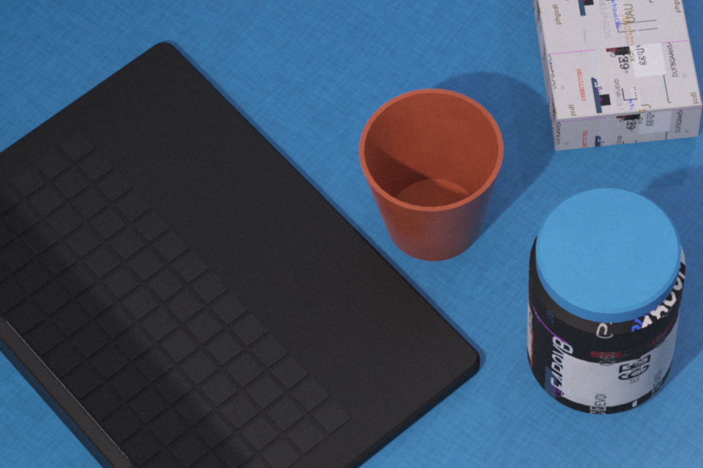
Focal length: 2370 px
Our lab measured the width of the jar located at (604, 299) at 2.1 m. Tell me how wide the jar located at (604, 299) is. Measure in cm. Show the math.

2.1 m can't be right, so I'll go by the picture.
Distance ≈ 131.3 cm
Edges: (528, 298), (681, 302)
Size in pixels = sqrt((681 - 528)^2 + (302 - 298)^2) = 153 px
Actual size = distance * size in pixels / focal length = 131.3 * 153 / 2370 = 8.5 cm
